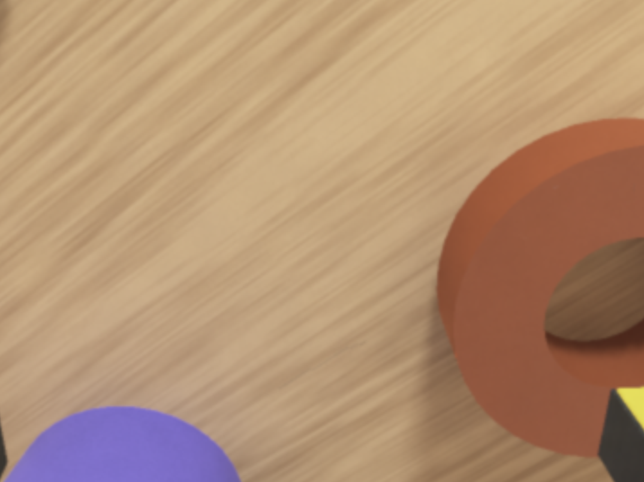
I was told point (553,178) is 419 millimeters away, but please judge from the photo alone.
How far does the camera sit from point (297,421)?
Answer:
184 millimeters
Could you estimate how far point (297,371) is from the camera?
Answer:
179 millimeters
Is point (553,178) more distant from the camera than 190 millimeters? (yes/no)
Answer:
No
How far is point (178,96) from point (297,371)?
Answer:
66 millimeters
